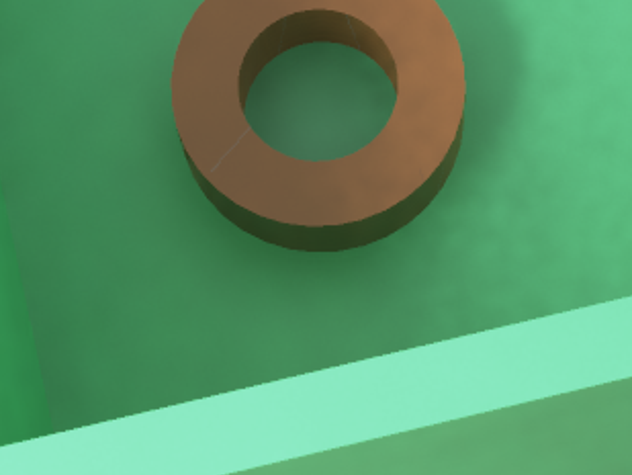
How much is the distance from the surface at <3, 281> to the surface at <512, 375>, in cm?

12.7

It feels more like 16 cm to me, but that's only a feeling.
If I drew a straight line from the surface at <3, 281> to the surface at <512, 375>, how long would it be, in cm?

12.7

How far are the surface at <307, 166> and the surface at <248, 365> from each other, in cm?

4.2

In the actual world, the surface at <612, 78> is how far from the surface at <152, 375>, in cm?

11.3

